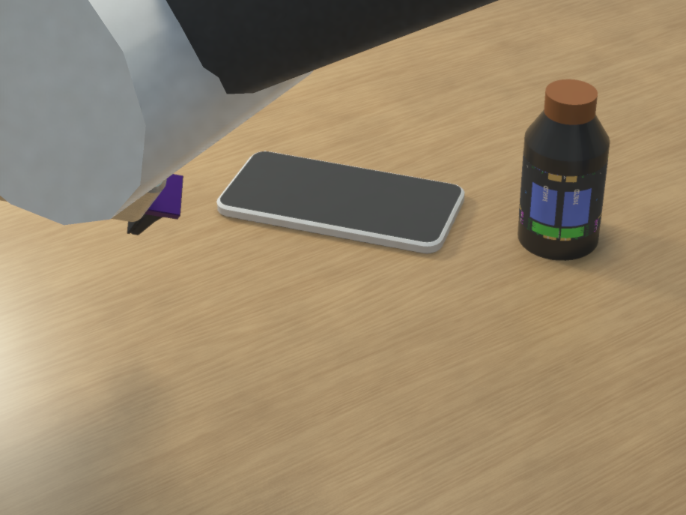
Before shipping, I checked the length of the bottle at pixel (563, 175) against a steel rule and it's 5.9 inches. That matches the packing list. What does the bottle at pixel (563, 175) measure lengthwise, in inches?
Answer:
5.9 inches.
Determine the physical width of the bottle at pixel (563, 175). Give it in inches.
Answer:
2.7 inches.
